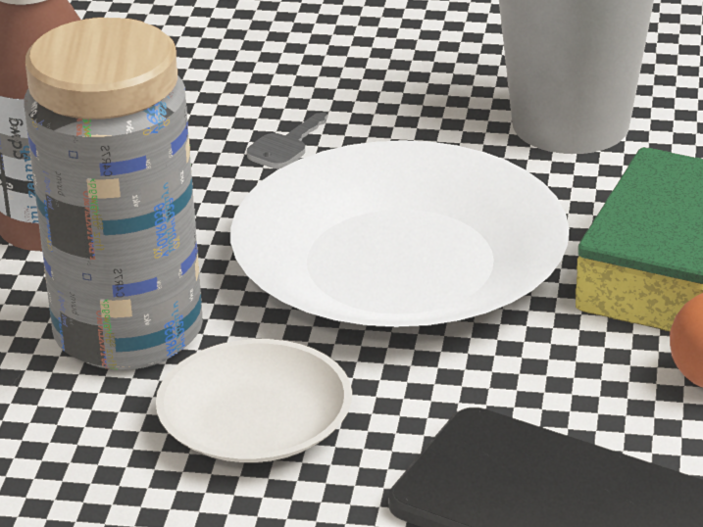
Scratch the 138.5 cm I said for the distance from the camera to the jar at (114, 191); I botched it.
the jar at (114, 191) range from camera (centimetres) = 83
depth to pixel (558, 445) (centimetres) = 82.5
